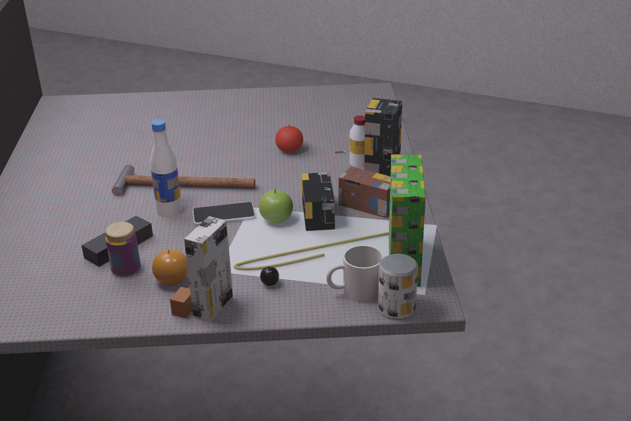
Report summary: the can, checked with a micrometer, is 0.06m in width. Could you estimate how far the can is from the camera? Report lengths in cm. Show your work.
True size ≈ 6.0 cm (your figure)
Opposite edges: (379, 285), (416, 287)
Size in pixels = √((416 − 379)² + (287 − 285)²) = 37 px
Focal length ≈ 870 px
Distance from the camera = focal length × true size / size in pixels = 870 × 6.0 / 37 = 141.1 cm
